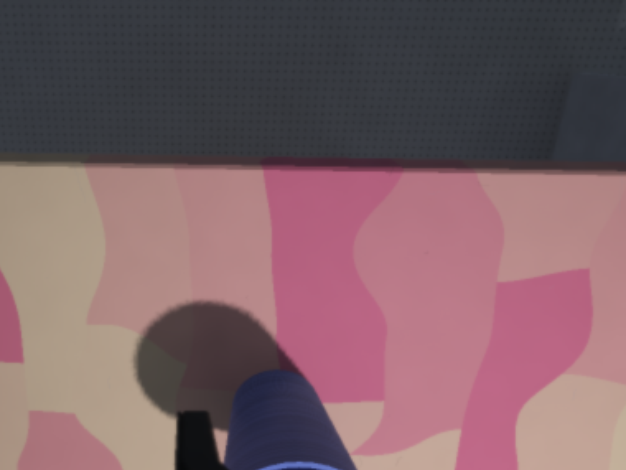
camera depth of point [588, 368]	39 centimeters
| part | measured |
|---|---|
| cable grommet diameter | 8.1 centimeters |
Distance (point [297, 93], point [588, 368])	88 centimeters
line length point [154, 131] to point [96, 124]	11.9 centimeters
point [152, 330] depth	33.3 centimeters
